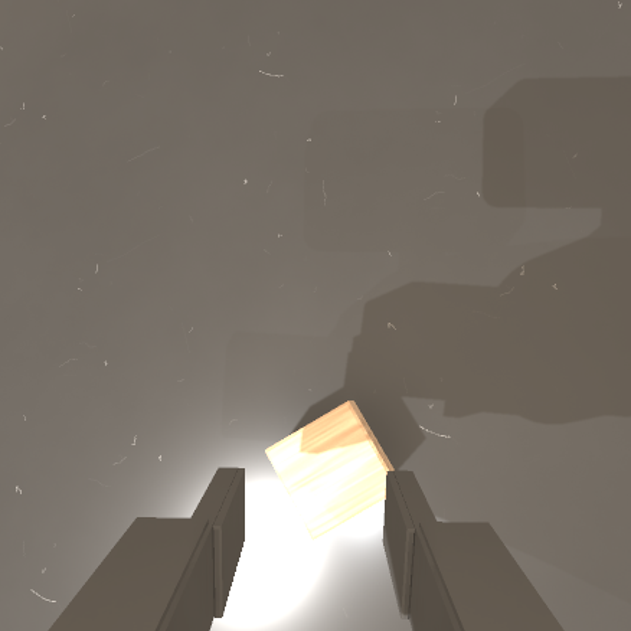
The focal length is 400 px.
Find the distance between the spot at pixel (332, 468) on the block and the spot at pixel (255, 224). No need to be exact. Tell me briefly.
About 14 cm.
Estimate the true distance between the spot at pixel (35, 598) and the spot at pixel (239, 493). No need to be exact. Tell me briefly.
It's about 19 cm.
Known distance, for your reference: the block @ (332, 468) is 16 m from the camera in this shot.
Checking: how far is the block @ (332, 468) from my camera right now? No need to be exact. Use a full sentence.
I think there's been a mix-up: it looks like 16 cm, not 16 m.
